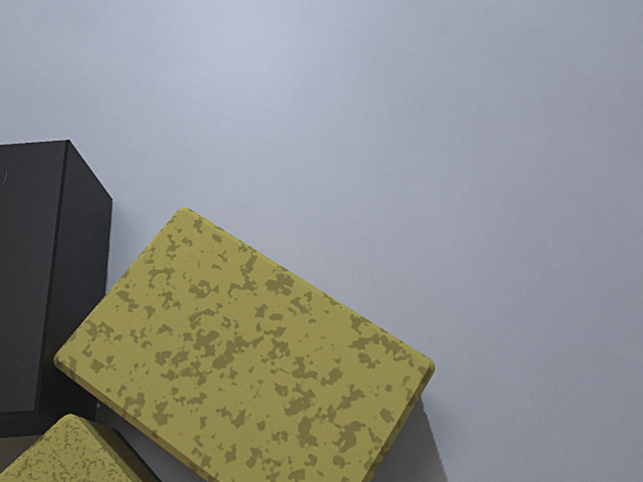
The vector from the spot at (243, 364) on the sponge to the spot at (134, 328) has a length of 3.5 centimetres.
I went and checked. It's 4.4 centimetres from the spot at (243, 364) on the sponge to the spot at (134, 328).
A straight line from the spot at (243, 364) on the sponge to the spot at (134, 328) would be 4.4 centimetres long.
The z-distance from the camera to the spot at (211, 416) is 21 centimetres.
